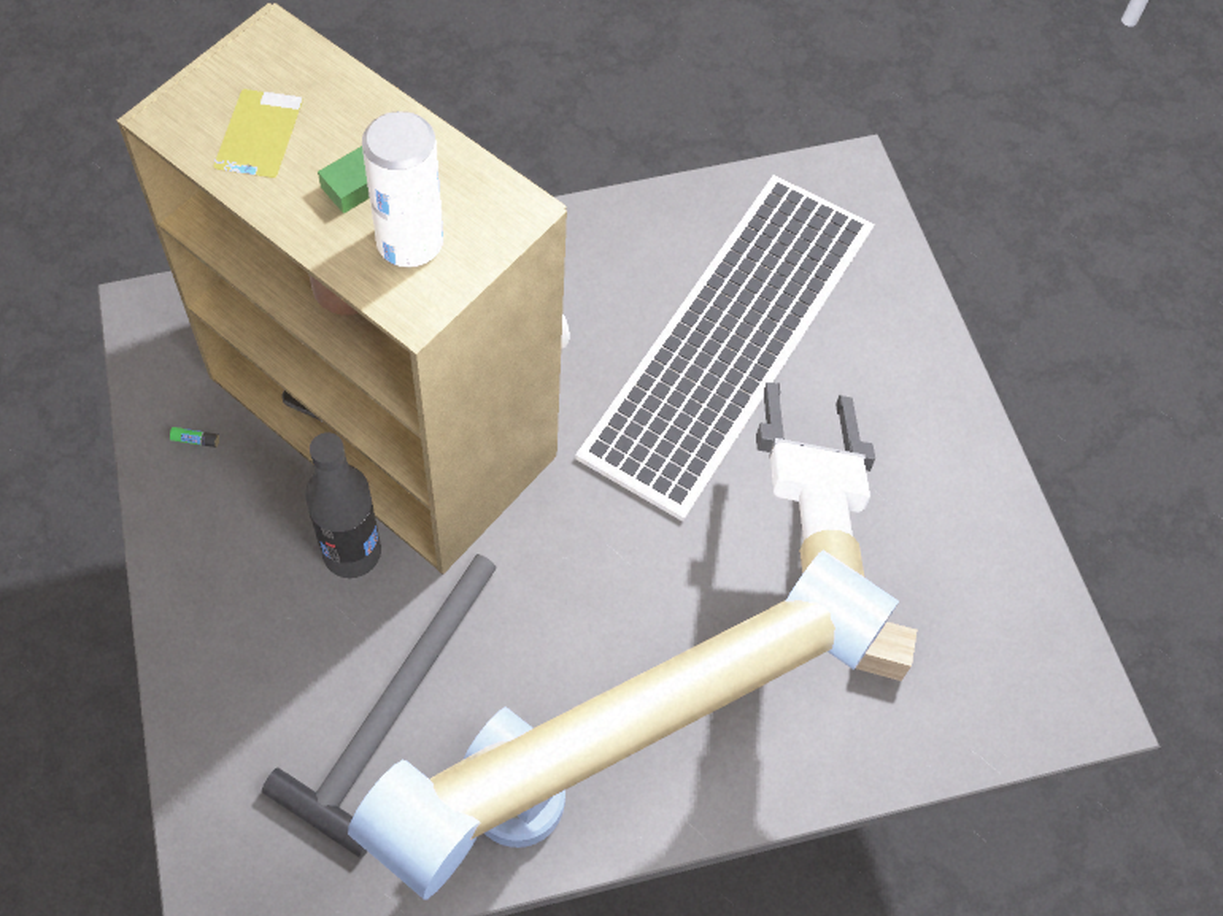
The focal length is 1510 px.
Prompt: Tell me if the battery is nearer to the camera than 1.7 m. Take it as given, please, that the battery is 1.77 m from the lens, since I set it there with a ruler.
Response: no

